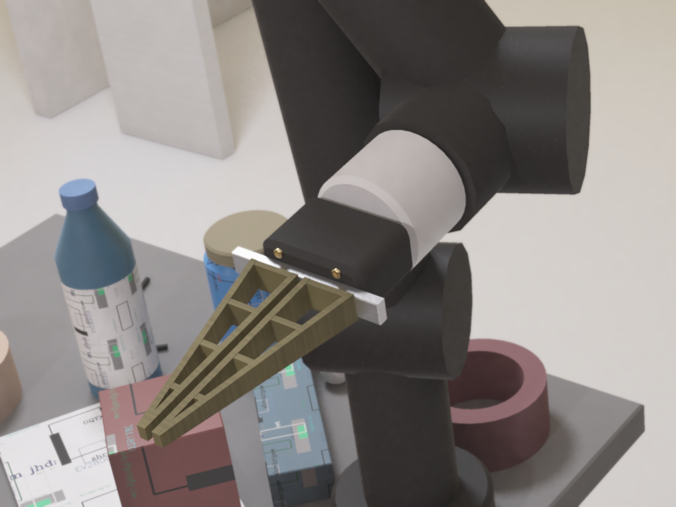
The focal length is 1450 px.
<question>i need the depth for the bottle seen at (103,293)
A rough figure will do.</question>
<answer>The scene depth at the bottle seen at (103,293) is 118 centimetres.</answer>
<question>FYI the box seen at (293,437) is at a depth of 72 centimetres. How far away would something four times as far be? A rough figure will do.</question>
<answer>It works out to 288 centimetres.</answer>
